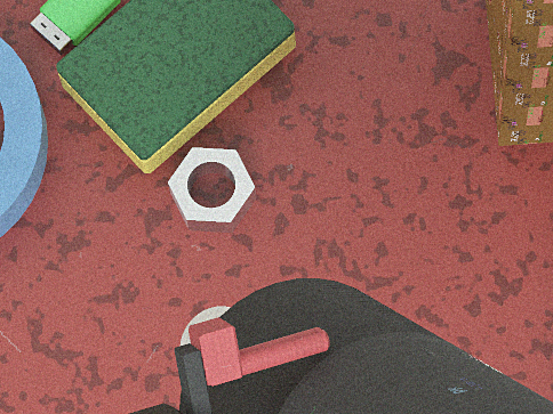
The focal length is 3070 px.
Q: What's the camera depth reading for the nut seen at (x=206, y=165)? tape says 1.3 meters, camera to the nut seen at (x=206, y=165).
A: 1.3 meters
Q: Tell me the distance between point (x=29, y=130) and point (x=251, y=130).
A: 0.1 meters
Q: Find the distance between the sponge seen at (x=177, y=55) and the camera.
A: 1.3 meters
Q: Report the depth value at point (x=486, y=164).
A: 1.3 meters
